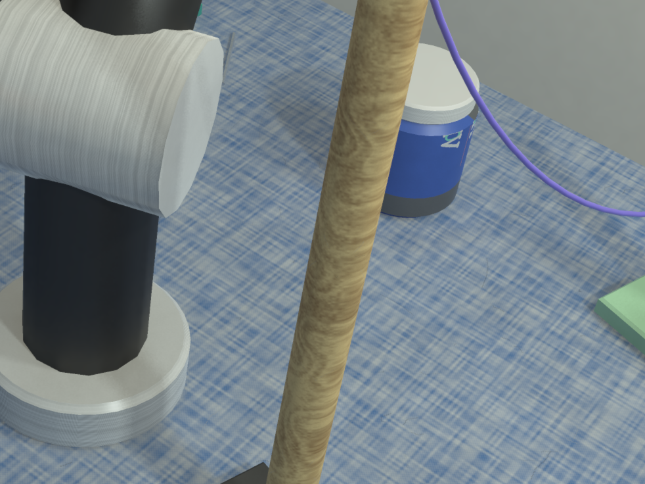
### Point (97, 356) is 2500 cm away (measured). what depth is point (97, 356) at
2500 cm can't be right. It looks like about 80.4 cm.

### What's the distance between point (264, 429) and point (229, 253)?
15 cm.

